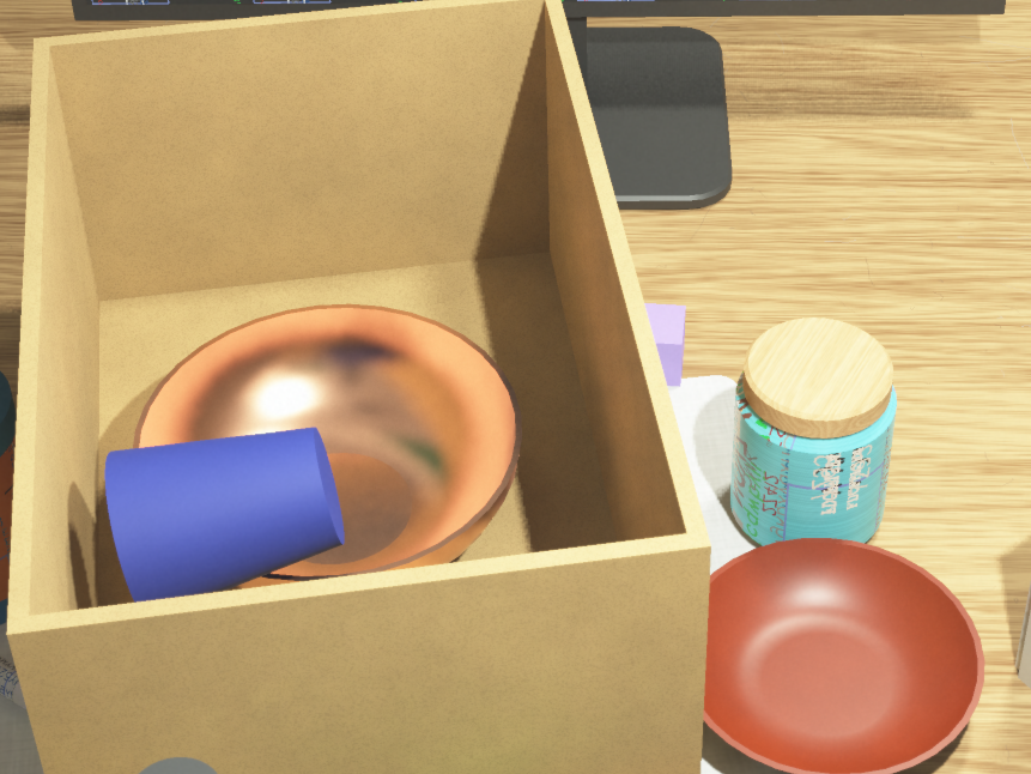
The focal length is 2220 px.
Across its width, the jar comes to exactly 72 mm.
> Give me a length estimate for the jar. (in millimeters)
About 102 mm
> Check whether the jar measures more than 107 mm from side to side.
No
